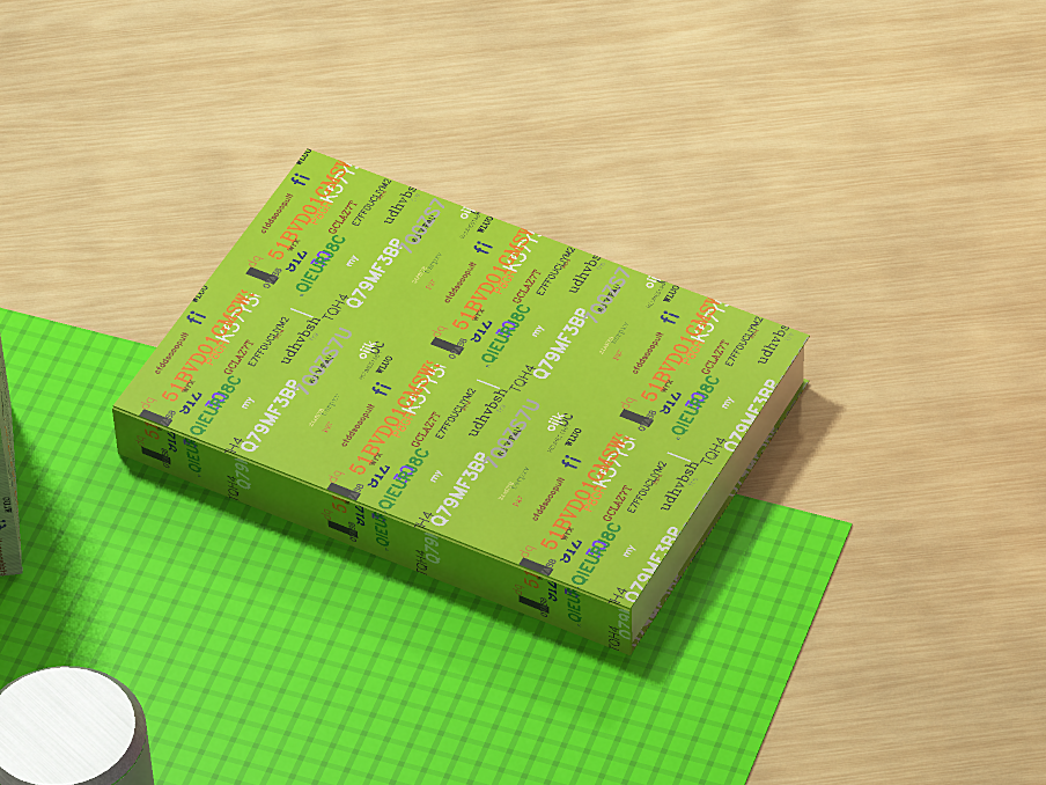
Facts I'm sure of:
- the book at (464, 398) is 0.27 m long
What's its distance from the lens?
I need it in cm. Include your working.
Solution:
Actual size ~ 27.0 cm (as stated)
Endpoints: (201, 290), (730, 499)
Size in pixels = sqrt((730 - 201)**2 + (499 - 290)**2) = 569 px
Focal length ~ 5580 px
Distance from the camera = focal length * actual size / size in pixels = 5580 * 27.0 / 569 = 264.8 cm
